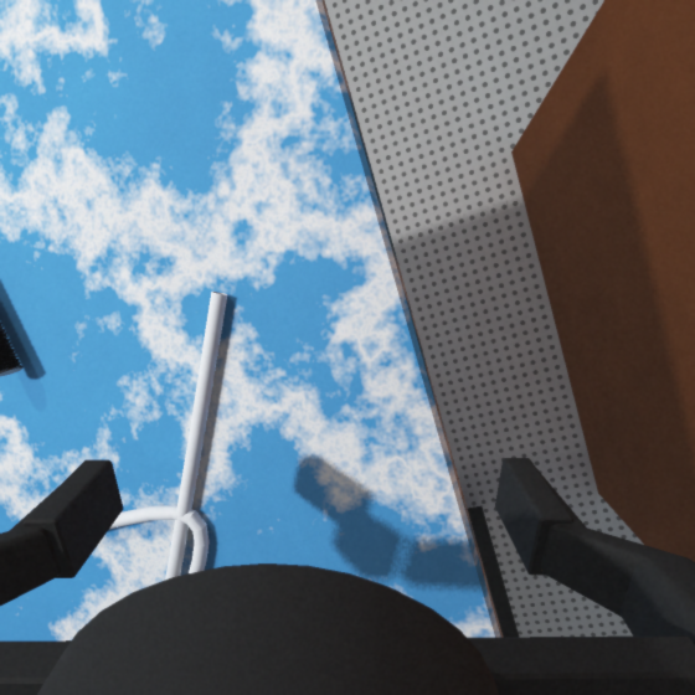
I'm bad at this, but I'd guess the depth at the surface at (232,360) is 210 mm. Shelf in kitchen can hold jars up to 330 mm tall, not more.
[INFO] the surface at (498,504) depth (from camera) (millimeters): 110
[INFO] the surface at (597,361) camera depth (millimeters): 760
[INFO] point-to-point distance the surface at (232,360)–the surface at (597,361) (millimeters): 805
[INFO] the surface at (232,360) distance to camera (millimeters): 158
